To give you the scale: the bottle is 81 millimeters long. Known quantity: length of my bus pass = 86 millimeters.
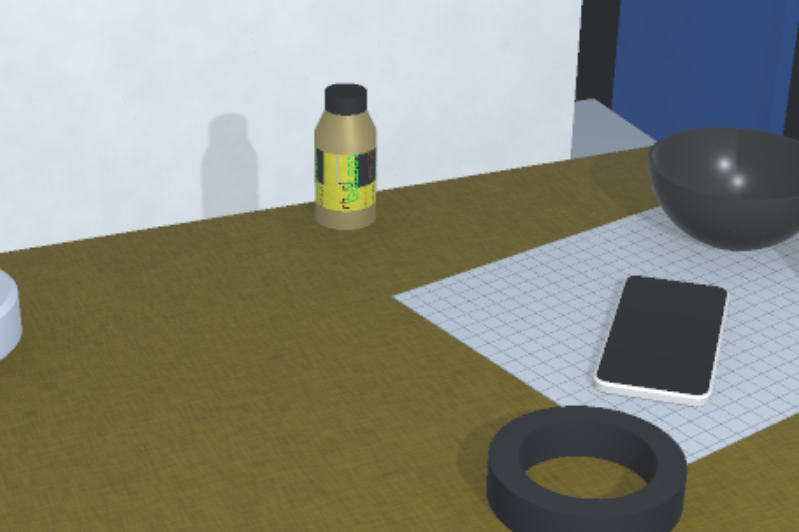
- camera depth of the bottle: 896 millimeters
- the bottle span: 81 millimeters
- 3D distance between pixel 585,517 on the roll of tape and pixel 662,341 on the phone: 173 millimeters
